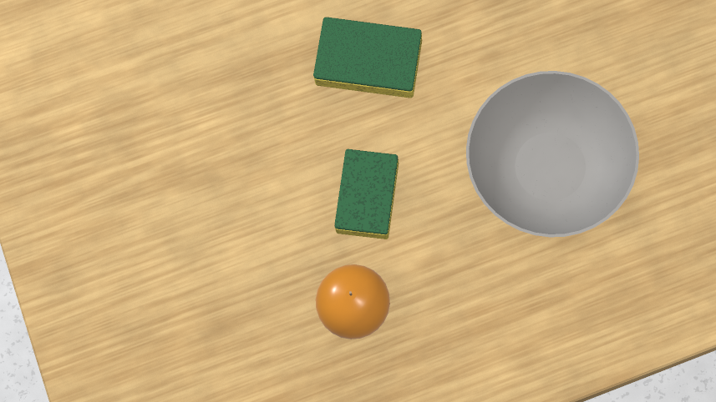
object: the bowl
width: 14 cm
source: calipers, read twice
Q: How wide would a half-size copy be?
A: 7 cm
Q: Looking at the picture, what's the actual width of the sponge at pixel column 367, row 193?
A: 4 cm
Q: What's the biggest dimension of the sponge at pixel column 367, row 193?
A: 7 cm
